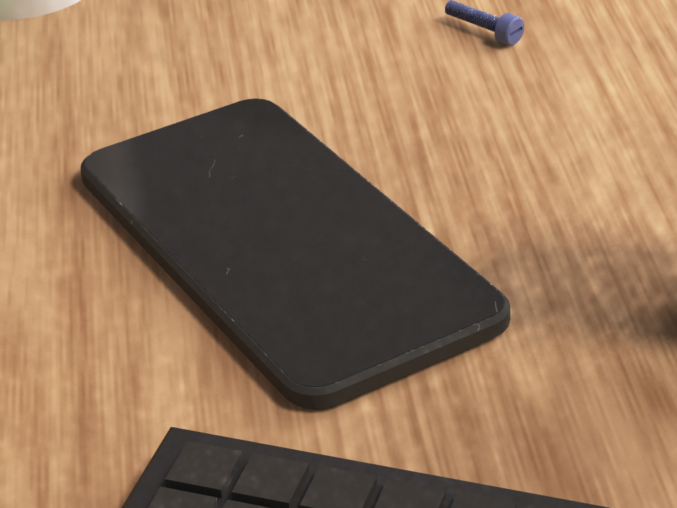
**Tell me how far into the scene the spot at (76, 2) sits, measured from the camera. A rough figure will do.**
Approximately 30 inches.

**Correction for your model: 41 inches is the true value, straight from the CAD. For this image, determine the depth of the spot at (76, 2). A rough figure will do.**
The camera is 41 inches from the spot at (76, 2).

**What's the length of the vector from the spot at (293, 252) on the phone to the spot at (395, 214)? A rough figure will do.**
It comes to 2 inches.

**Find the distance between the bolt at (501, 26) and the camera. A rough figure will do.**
Depth: 38 inches.

